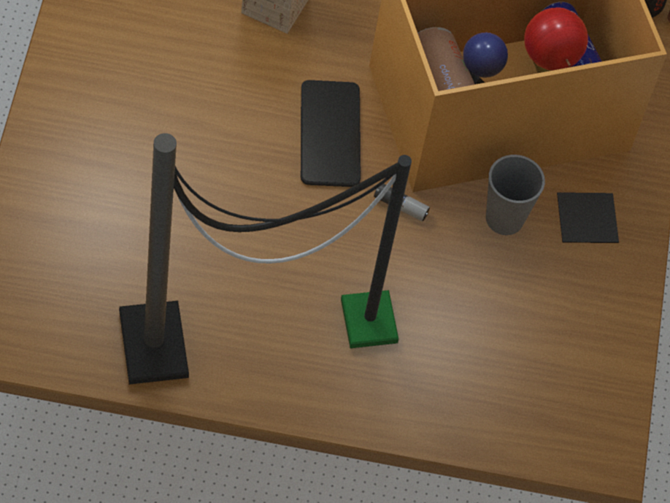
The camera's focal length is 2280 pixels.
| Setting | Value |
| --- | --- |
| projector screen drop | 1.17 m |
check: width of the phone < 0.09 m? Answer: Yes
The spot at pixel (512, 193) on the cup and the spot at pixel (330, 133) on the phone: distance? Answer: Just about 0.25 m.
